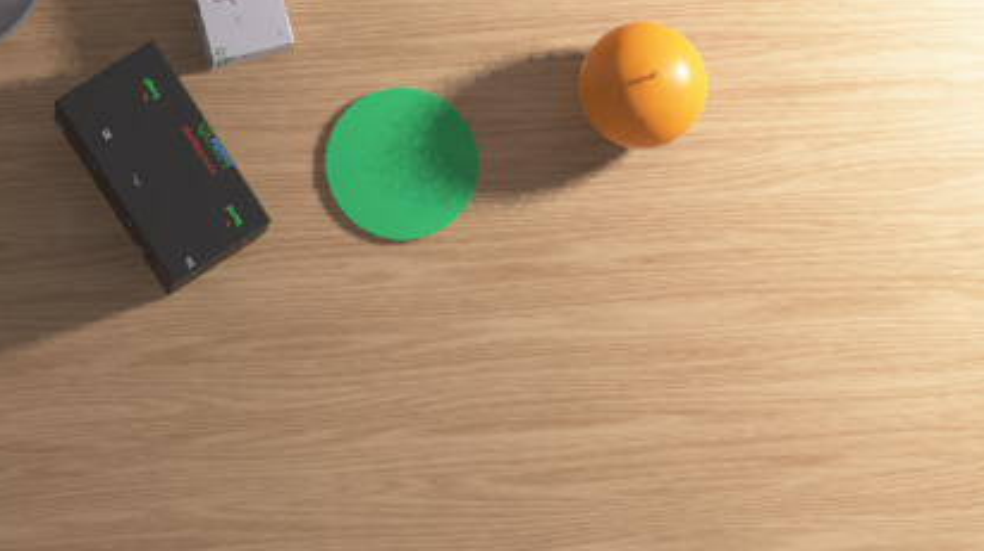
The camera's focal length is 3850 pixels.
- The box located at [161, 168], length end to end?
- Roughly 0.4 feet at its longest.
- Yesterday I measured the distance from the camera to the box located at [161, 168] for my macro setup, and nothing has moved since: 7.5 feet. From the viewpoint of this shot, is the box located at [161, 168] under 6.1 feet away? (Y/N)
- N
